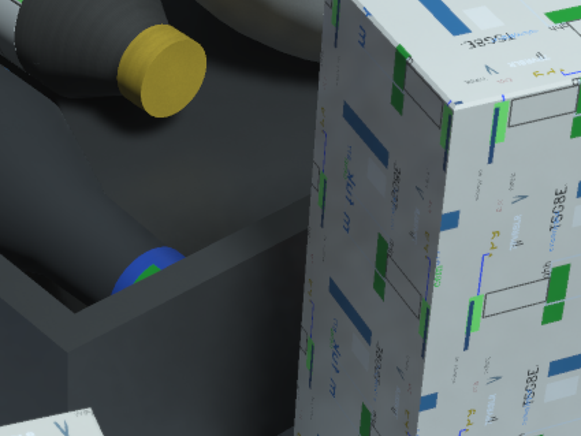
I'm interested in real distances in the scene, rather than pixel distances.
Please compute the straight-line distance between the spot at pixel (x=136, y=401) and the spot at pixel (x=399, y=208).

108 mm

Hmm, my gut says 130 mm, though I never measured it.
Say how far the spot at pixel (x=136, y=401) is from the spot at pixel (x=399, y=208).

Roughly 108 mm.

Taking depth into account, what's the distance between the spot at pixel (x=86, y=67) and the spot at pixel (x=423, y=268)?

I'd say 259 mm.

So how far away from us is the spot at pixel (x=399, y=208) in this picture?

I'd say 523 mm.

